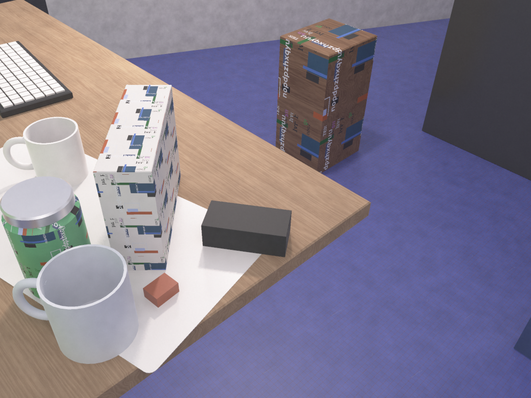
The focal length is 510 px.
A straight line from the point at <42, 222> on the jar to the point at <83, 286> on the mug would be 9.4 cm long.
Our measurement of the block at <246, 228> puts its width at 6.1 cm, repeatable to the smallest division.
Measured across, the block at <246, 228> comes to 6.1 cm.
